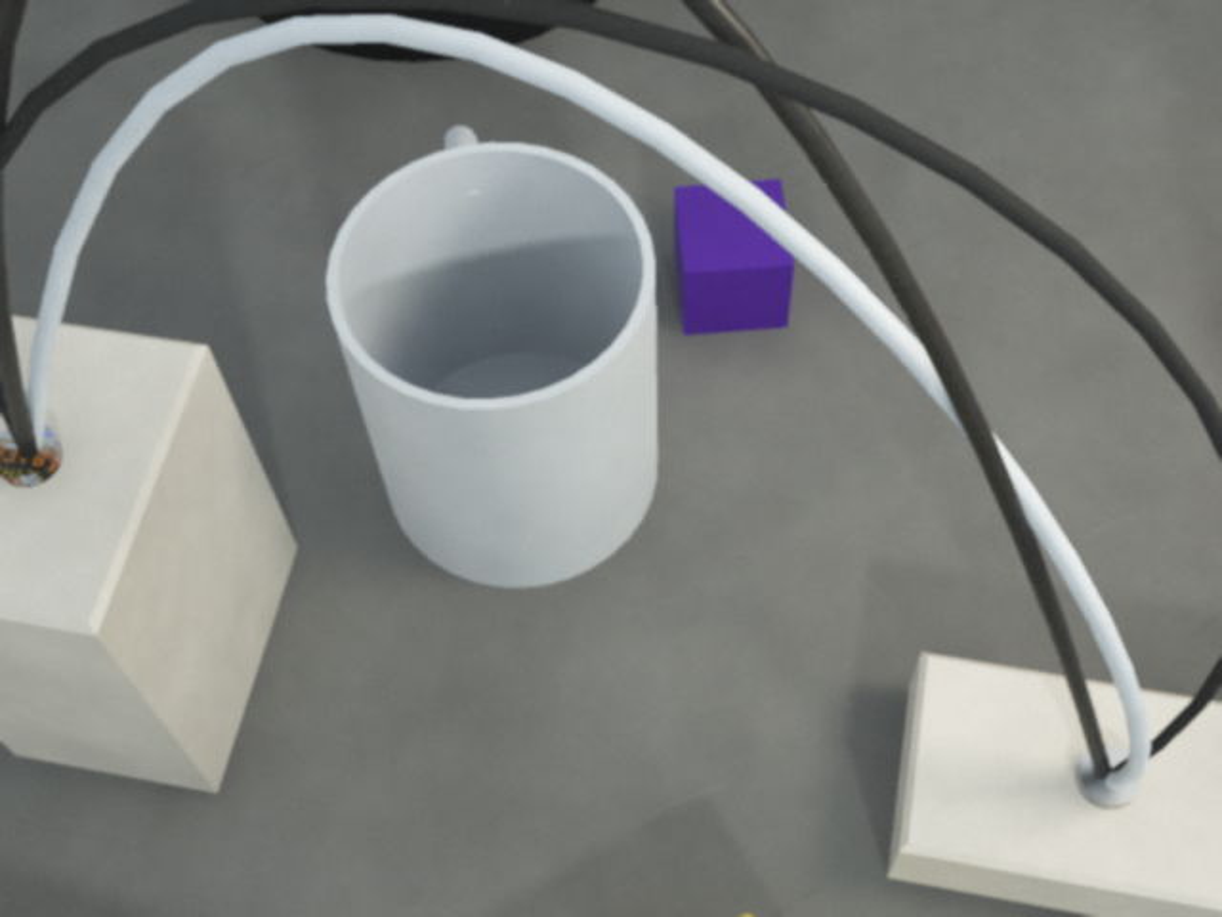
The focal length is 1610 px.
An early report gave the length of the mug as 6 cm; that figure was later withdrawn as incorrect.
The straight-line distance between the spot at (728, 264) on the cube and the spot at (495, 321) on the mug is 8 cm.
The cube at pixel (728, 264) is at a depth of 53.4 cm.
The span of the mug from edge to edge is 8.7 cm.
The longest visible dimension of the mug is 13.9 cm.
